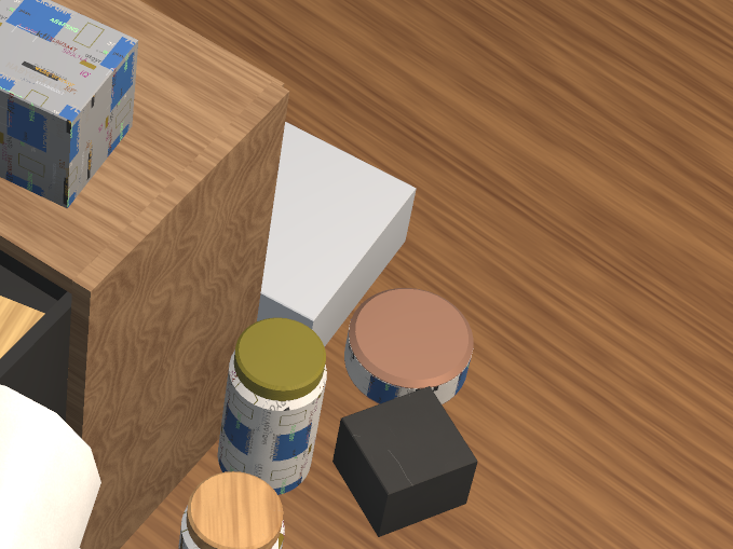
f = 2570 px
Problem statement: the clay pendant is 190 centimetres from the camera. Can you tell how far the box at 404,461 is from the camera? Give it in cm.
165
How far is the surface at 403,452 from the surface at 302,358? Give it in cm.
10
